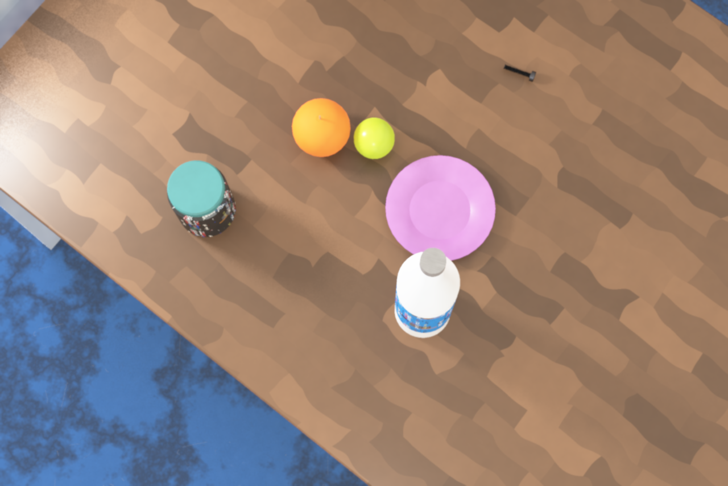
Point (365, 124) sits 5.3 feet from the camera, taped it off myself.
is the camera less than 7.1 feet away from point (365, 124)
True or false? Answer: True
